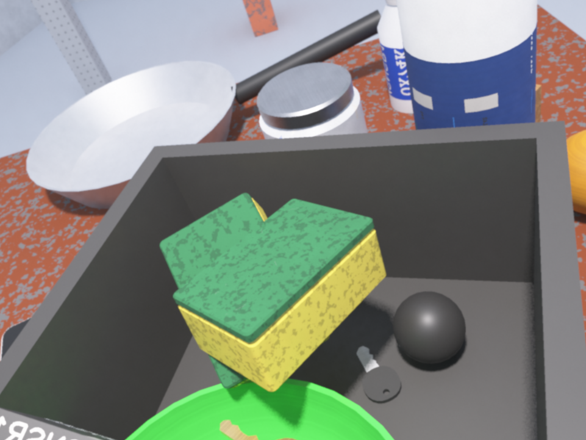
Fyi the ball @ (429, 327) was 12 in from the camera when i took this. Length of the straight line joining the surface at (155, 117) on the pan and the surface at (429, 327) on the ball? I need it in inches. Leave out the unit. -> 18.3
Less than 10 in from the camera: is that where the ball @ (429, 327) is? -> No.
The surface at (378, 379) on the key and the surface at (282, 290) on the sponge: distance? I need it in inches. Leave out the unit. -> 4.6
